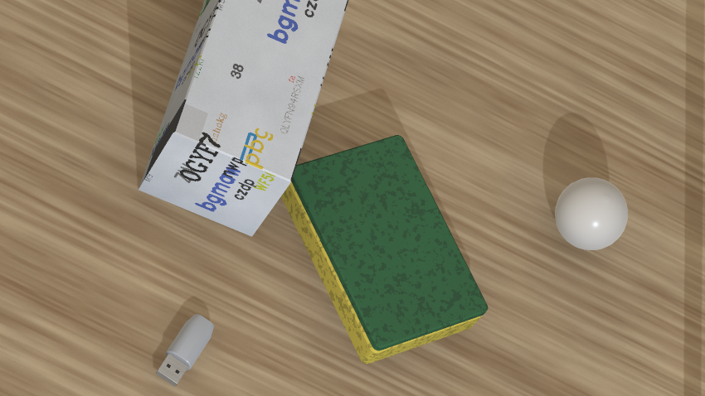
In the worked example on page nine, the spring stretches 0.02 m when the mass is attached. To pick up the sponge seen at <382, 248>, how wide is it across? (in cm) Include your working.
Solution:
Distance ≈ 141.9 cm
Opposite edges: (320, 277), (442, 217)
Size in the image = √((442 − 320)² + (277 − 217)²) = 136 px
Focal length ≈ 2690 px
Real size = distance × size in the image / focal length = 141.9 × 136 / 2690 = 7.2 cm
